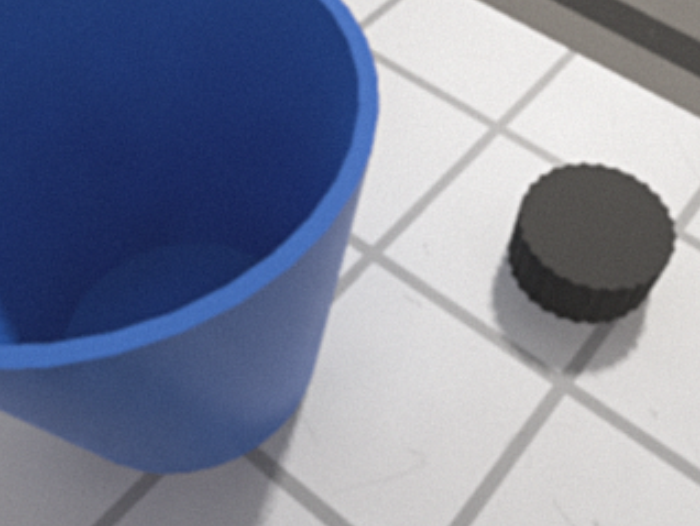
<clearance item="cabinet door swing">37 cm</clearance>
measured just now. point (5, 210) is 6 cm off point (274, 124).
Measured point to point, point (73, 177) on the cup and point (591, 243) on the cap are 12 cm apart.
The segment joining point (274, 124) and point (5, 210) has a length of 6 cm.
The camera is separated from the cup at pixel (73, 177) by 17 cm.
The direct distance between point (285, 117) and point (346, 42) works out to 4 cm.
